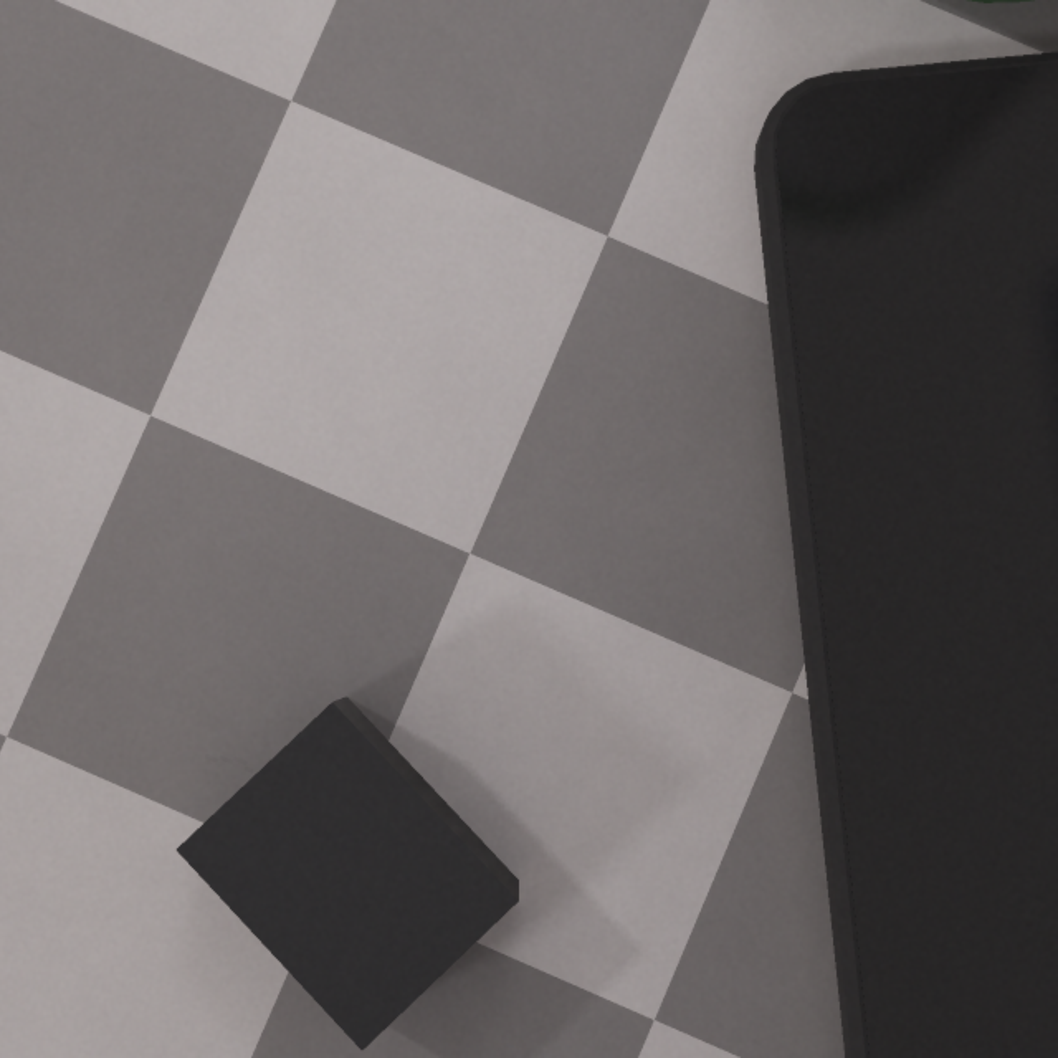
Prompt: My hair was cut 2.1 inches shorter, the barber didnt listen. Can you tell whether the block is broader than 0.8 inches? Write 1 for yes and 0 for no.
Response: 1

